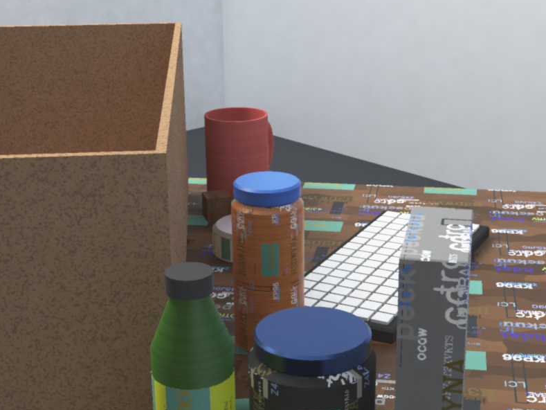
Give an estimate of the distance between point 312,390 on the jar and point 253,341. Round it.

about 6 centimeters

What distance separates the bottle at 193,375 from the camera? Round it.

about 61 centimeters

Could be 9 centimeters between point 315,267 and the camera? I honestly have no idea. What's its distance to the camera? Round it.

about 103 centimeters

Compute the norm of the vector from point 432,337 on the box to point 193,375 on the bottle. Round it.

about 15 centimeters

